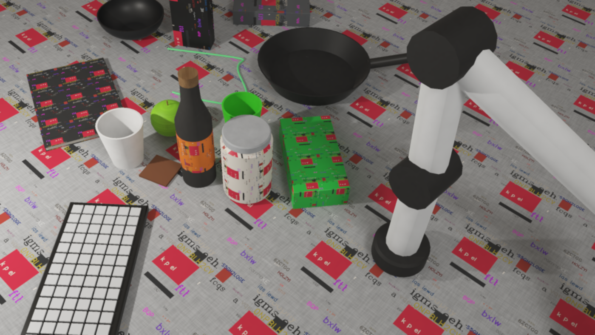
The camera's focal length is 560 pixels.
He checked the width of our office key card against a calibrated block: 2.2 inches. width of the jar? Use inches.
Around 3.2 inches.
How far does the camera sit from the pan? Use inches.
Around 48.4 inches.
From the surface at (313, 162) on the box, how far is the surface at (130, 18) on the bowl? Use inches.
Around 25 inches.
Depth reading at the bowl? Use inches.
Around 51.5 inches.
